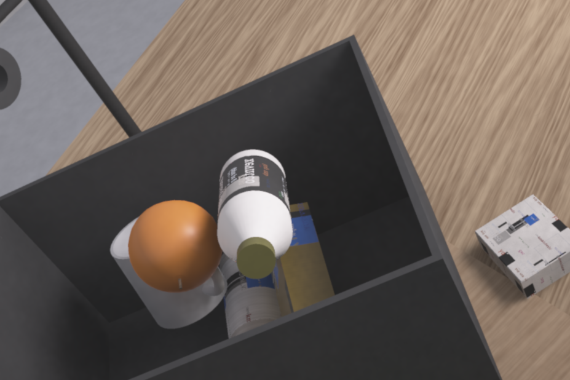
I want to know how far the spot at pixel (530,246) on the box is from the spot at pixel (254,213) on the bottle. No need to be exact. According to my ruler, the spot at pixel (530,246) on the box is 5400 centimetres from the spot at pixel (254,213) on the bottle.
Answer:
Roughly 29 centimetres. The 5400 centimetres figure must have the wrong number or unit.
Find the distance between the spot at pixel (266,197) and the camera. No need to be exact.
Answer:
~73 centimetres
